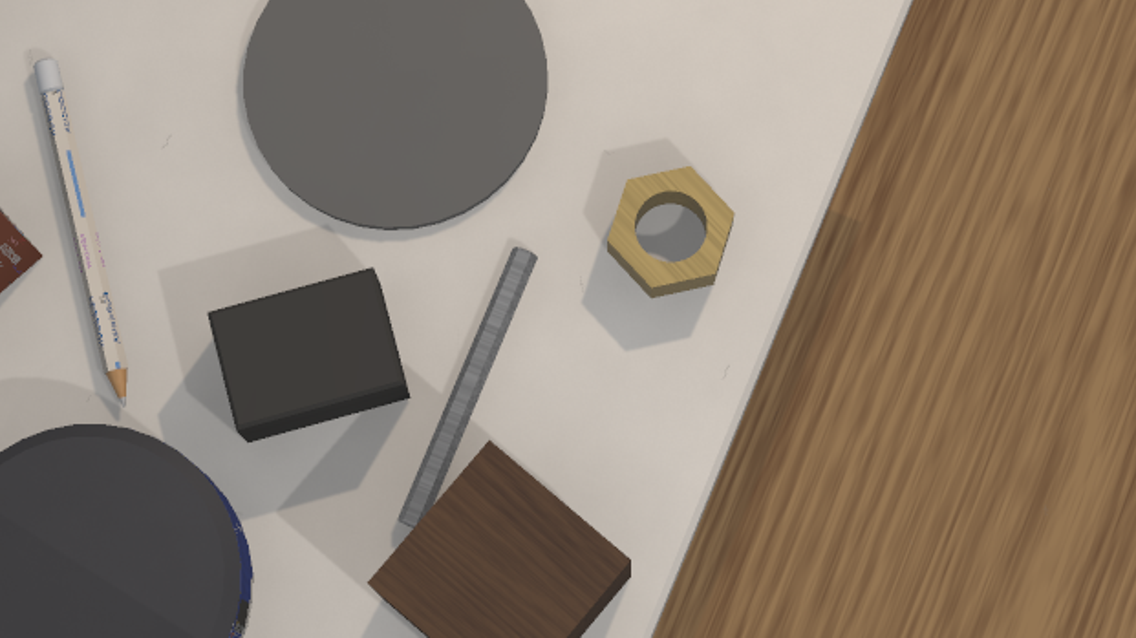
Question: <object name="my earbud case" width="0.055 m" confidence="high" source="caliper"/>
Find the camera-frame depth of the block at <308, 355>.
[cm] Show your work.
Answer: True size ≈ 4.8 cm
Opposite edges: (224, 378), (391, 332)
Size in pixels = √((391 - 224)² + (378 - 332)²) = 173 px
Focal length ≈ 2920 px
Depth = focal length × true size / size in pixels = 2920 × 4.8 / 173 = 81.0 cm
